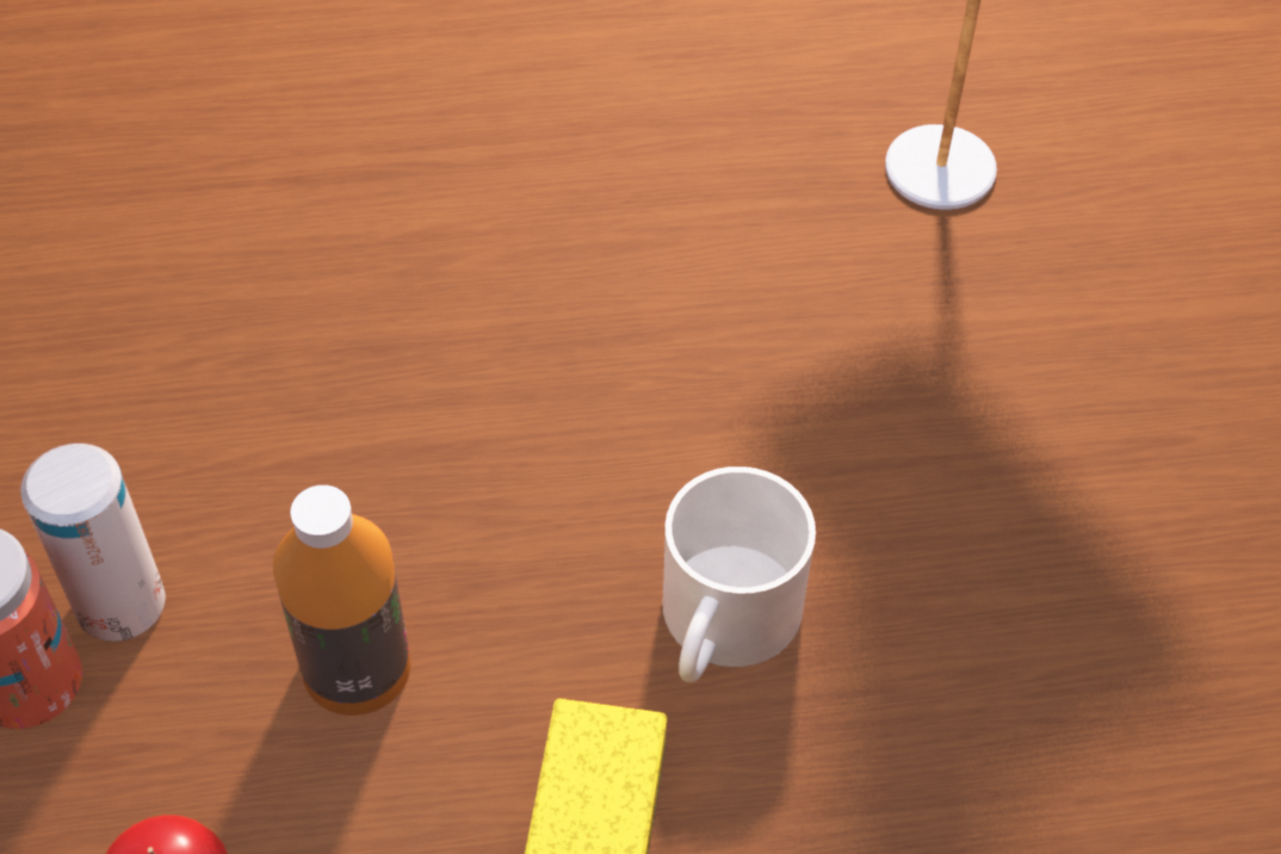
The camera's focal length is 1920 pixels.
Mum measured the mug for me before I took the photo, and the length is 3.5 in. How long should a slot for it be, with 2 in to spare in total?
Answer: 5.5 in
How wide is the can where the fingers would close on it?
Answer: 1.6 in
